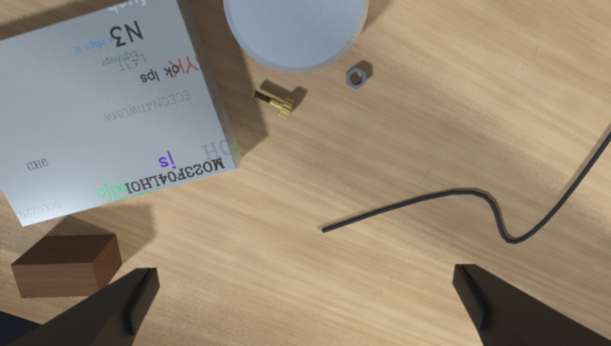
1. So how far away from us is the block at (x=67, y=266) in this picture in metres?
Around 0.285 meters.
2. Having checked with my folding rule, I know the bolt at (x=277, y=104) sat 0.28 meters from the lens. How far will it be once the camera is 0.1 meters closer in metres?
That would be 0.18 meters.
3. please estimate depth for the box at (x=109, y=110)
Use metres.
0.263 meters from the camera.
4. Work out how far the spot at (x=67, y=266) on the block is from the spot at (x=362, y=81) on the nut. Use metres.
Straight line: 0.239 meters.
